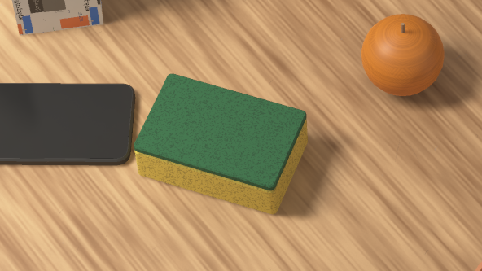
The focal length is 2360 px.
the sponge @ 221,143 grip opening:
0.3 ft
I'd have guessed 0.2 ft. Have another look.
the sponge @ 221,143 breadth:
0.3 ft
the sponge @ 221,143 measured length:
0.4 ft
